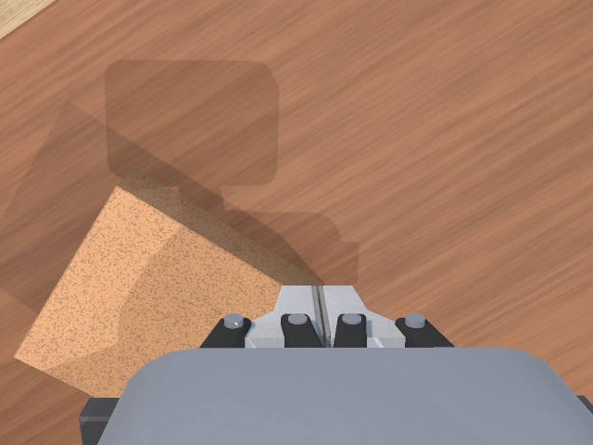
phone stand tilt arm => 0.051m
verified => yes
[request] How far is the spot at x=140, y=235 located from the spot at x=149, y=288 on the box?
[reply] about 0.027m
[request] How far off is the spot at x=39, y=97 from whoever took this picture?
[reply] about 0.256m
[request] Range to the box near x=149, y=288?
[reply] about 0.246m
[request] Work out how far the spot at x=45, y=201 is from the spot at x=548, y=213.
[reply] about 0.281m
